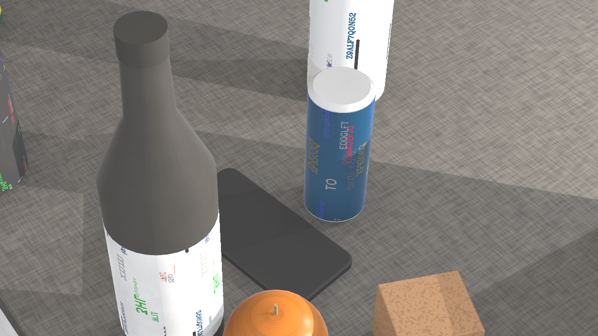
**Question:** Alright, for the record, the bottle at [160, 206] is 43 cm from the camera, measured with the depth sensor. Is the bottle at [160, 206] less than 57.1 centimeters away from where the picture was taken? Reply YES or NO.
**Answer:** YES

